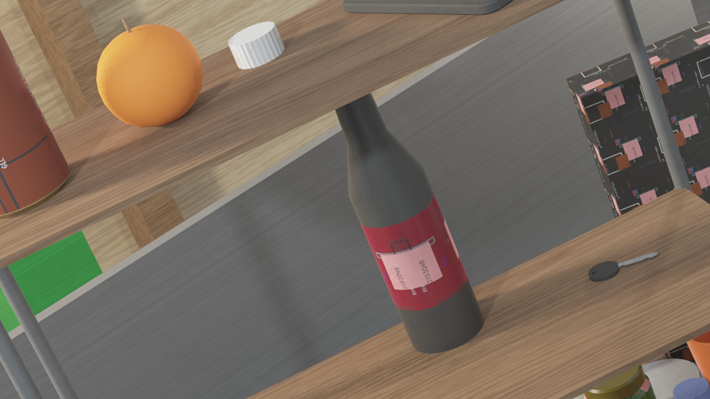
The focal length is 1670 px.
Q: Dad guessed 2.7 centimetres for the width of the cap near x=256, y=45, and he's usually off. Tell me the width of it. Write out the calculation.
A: Distance from the camera: about 116.9 cm
Edge pixels: (234, 55), (279, 35)
Apparent span = sqrt((279 - 234)^2 + (55 - 35)^2) = 49 px
Real span = distance from the camera * apparent span / focal length = 116.9 * 49 / 1670 = 3.4 cm
